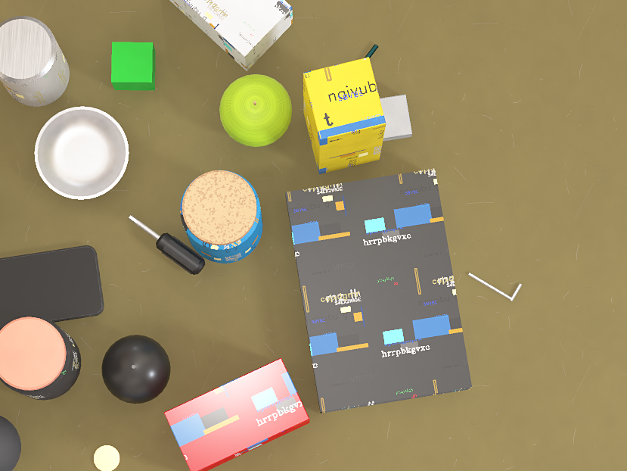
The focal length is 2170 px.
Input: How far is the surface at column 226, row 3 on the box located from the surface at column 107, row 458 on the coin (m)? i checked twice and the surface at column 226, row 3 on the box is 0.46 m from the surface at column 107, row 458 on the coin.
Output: 0.46
